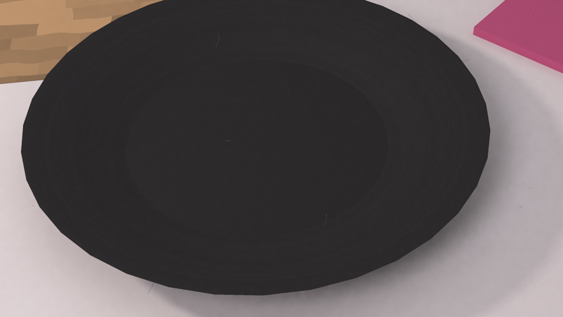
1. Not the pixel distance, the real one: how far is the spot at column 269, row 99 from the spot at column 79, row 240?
About 167 mm
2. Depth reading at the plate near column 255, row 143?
About 602 mm
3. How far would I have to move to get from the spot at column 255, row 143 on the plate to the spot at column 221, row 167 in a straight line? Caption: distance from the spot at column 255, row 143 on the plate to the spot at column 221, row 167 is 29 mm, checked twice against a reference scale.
29 mm
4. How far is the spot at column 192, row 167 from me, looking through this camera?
About 595 mm
